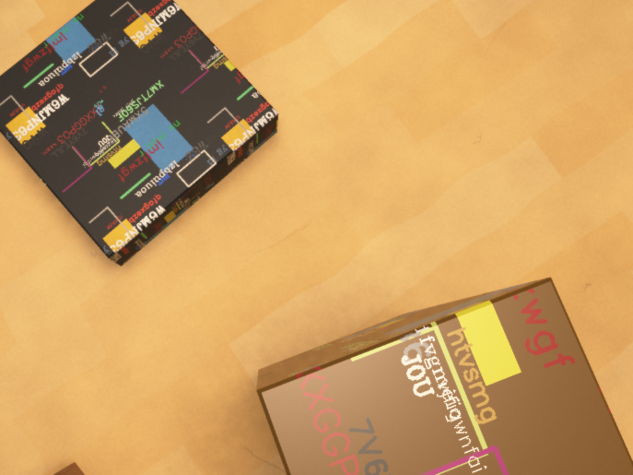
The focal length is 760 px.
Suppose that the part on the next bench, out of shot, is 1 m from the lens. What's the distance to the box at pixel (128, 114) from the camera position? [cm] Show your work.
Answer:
Actual span ~ 8.5 cm
Edges: (45, 183), (210, 41)
Span in pixels = sqrt((210 - 45)**2 + (183 - 41)**2) = 218 px
Depth = focal length * actual span / span in pixels = 760 * 8.5 / 218 = 29.6 cm
